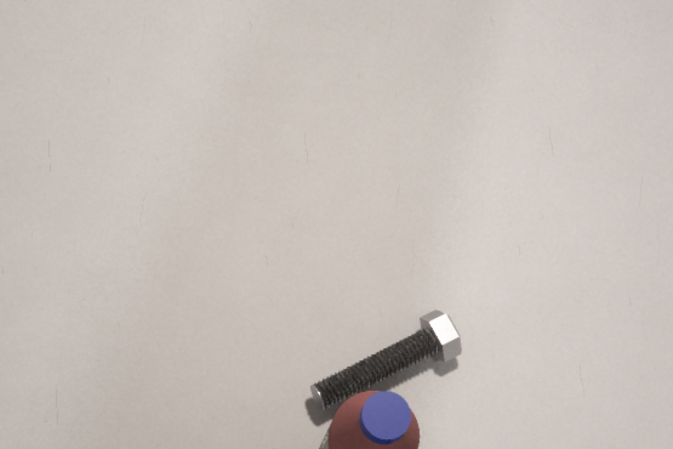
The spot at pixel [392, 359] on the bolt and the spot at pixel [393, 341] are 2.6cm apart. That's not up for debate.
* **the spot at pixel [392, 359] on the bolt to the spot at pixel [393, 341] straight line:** 2.6cm
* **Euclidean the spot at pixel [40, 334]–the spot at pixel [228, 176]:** 14.7cm
